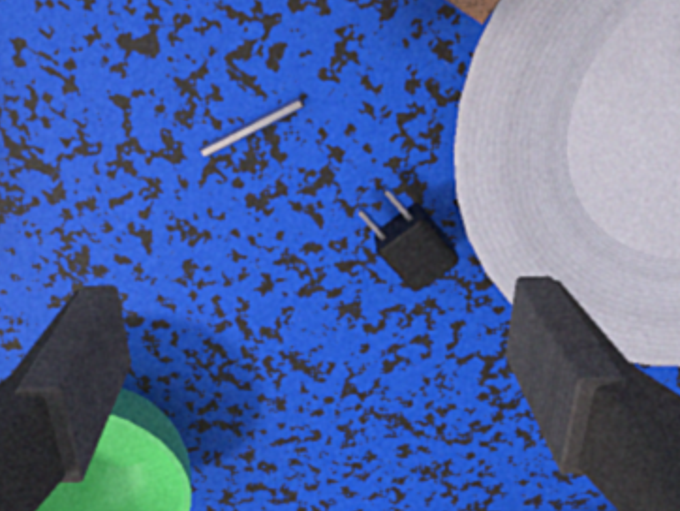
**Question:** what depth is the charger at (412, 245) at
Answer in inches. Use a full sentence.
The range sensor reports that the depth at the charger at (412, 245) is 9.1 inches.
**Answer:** The charger at (412, 245) sits 9.1 inches from the camera.

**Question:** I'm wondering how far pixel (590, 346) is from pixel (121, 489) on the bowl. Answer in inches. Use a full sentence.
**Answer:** The direct distance between pixel (121, 489) on the bowl and pixel (590, 346) works out to 10.2 inches.

